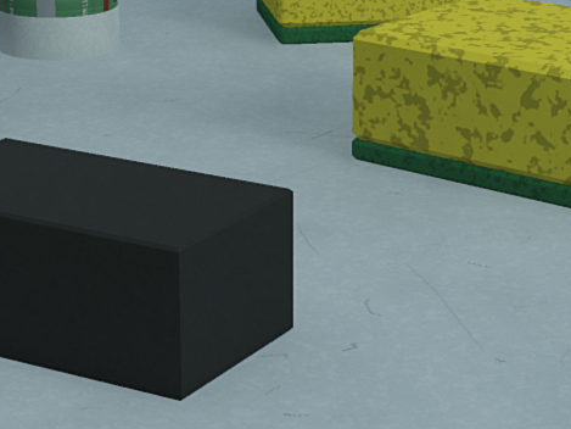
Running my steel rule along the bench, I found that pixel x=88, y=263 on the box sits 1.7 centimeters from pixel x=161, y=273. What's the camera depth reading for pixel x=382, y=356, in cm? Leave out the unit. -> 40.4
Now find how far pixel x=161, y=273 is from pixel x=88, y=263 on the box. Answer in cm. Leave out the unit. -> 1.7
